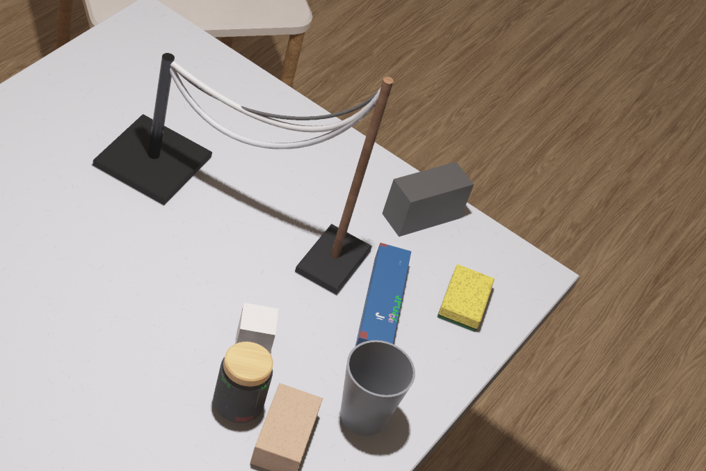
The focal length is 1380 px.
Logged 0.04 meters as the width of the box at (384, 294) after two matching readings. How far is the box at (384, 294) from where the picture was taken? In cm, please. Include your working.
Actual span = 4.0 cm, as given
Edges: (366, 294), (400, 301)
Apparent span = √((400 − 366)² + (301 − 294)²) = 35 px
Distance = focal length × actual span / apparent span = 1380 × 4.0 / 35 = 157.7 cm
